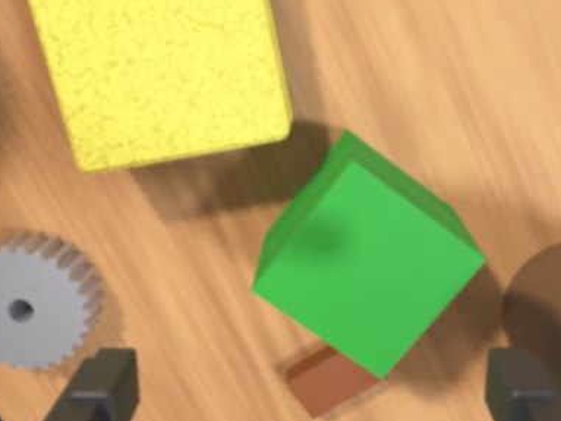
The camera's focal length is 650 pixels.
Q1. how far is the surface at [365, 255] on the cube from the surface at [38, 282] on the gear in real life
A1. 12.4 cm.

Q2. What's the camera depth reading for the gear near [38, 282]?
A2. 24.3 cm.

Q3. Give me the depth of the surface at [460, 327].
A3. 25.7 cm.

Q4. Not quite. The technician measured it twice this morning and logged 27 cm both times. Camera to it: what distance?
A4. 27 cm.

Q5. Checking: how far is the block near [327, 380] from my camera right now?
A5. 26.7 cm.

